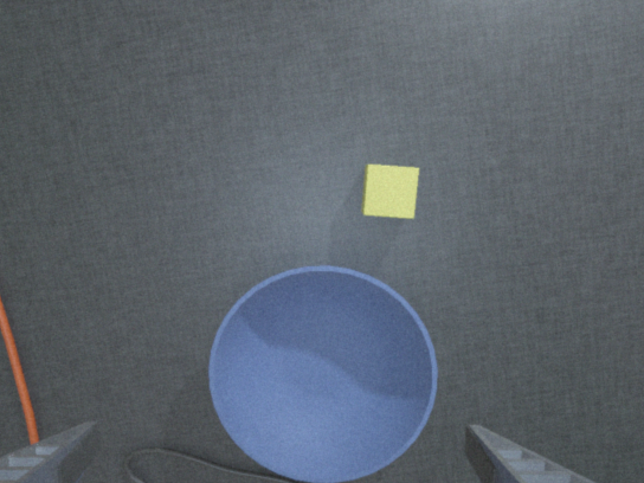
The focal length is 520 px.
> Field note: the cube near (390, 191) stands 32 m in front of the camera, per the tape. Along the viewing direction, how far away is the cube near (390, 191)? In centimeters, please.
About 31.5 centimetres, going by the photo. Is 32 m a typo?
